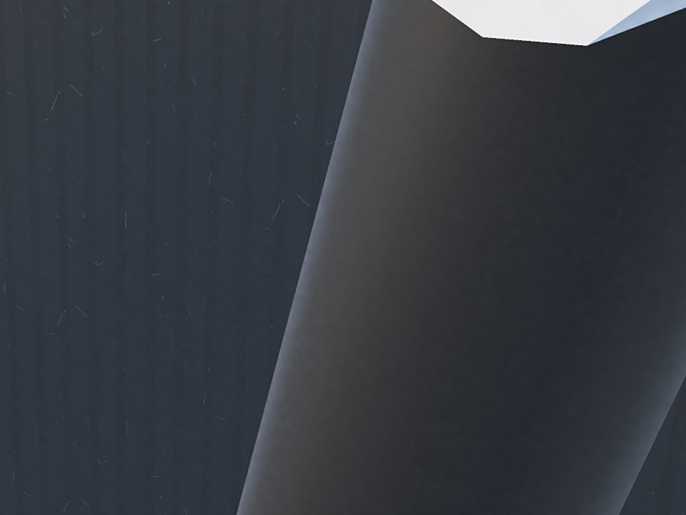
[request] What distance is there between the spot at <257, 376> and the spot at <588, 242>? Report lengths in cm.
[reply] 89.6 centimetres.
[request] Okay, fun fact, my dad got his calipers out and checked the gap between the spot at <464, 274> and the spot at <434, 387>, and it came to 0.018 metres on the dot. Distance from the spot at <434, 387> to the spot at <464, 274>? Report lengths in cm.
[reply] 1.8 centimetres.
